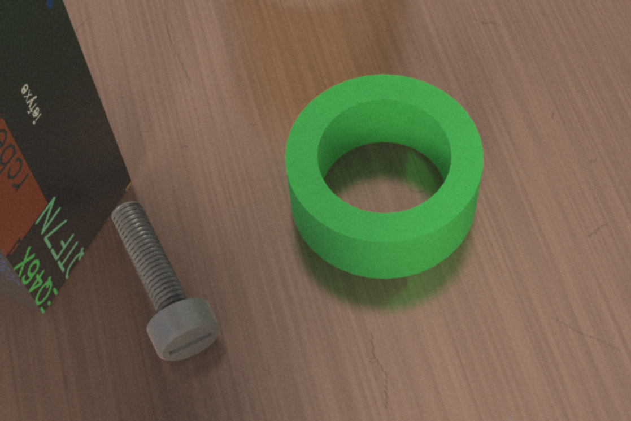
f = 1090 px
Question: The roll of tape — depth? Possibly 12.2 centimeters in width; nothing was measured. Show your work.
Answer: Actual span ≈ 4.6 cm
Edges: (287, 176), (481, 176)
Span in pixels = 481 - 287 = 194 px
Depth = focal length * actual span / span in pixels = 1090 * 4.6 / 194 = 25.8 cm
